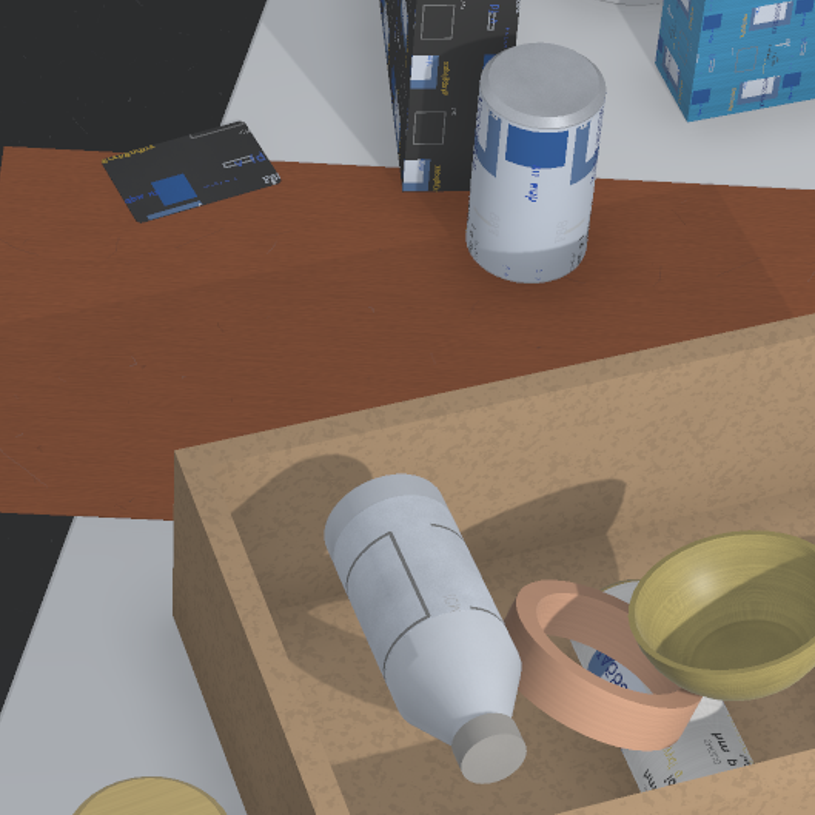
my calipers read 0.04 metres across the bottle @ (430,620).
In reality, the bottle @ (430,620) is 0.04 metres wide.
